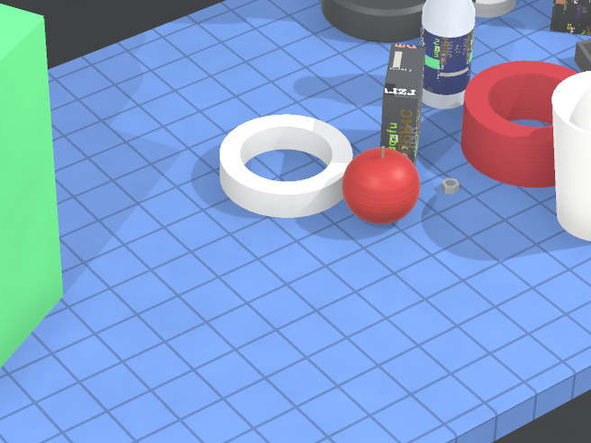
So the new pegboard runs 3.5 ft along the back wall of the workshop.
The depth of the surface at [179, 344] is 5 ft.
